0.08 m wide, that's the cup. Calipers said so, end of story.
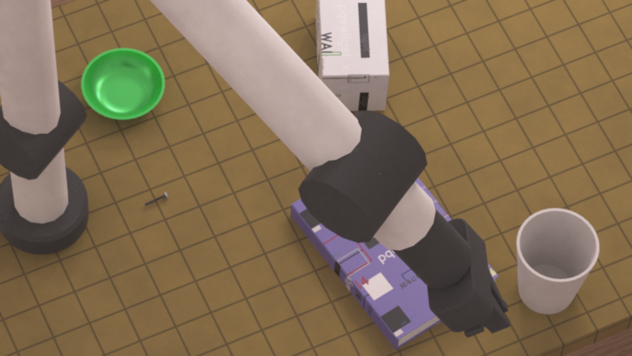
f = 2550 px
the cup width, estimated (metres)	0.08
